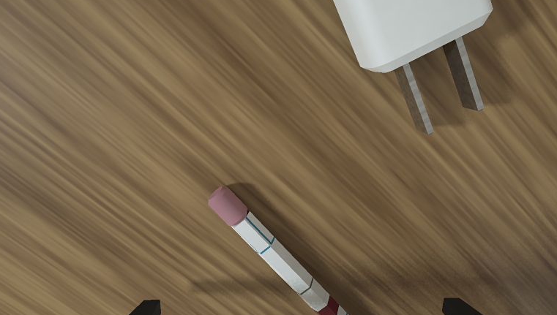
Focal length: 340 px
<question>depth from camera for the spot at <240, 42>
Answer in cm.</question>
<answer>8.4 cm</answer>
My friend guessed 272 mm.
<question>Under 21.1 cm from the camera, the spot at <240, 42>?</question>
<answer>yes</answer>
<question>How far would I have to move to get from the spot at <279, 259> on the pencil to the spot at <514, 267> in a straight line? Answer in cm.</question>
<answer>7.5 cm</answer>
